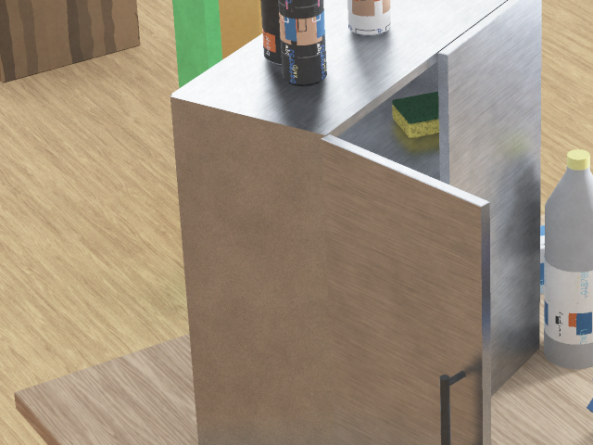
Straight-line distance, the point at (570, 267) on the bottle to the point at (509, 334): 0.12 m.
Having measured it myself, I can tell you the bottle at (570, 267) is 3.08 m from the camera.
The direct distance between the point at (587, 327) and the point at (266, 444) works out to 0.53 m.
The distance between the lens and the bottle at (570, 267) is 3.08 m.
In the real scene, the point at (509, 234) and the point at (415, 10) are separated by 0.35 m, point to point.
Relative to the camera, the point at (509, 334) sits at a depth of 3.1 m.
